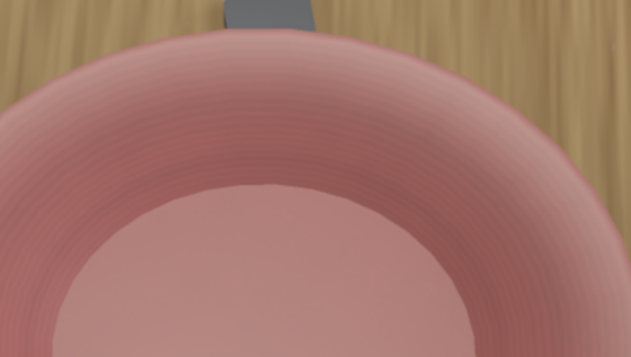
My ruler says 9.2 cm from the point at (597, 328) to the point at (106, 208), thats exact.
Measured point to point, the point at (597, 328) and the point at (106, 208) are 9.2 cm apart.
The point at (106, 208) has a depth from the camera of 64.2 cm.
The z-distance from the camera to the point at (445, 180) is 64.4 cm.
